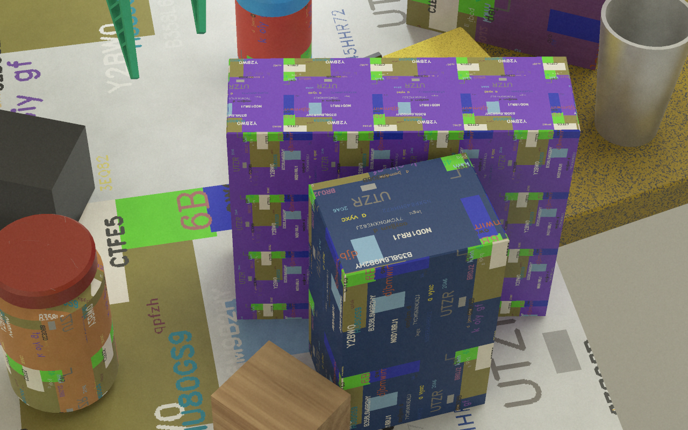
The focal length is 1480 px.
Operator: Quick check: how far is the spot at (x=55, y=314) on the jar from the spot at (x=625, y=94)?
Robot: 42.7 cm
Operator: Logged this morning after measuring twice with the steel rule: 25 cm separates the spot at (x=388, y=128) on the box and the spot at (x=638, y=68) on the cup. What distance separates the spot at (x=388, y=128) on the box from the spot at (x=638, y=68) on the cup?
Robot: 25 cm
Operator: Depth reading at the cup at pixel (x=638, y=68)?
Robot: 101.3 cm
